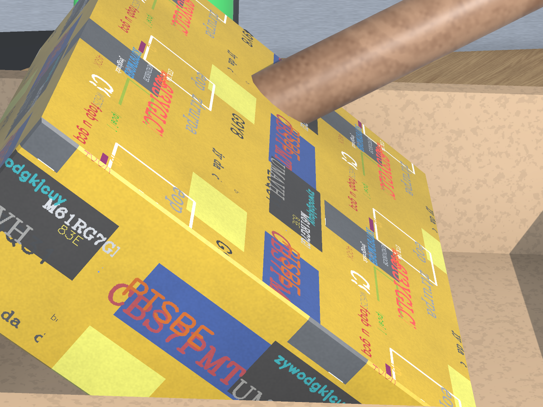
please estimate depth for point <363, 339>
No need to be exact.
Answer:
38cm.
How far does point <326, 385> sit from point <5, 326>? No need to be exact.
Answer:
9cm.
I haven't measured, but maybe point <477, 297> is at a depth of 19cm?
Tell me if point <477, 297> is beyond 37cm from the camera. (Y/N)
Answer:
Y.
